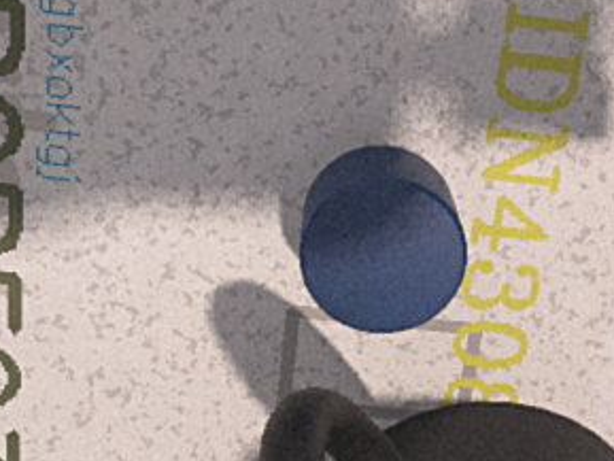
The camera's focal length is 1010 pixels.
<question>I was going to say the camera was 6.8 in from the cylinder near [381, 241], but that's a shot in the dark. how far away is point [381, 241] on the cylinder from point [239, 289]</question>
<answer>1.5 in</answer>
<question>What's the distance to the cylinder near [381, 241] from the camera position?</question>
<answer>6.7 in</answer>
